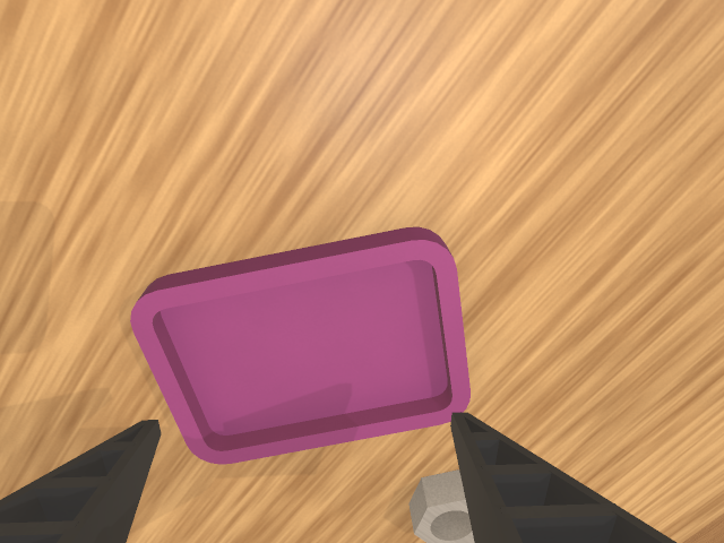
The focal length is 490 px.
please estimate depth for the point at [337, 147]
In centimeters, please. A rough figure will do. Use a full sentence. The distance between the lens and the point at [337, 147] is 13cm.
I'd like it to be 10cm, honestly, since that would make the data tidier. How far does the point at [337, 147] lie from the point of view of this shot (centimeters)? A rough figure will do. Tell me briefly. The point at [337, 147] is at a depth of 13cm.
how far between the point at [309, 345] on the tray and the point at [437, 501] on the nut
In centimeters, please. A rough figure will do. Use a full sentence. The 3D distance between the point at [309, 345] on the tray and the point at [437, 501] on the nut comes to 8cm.
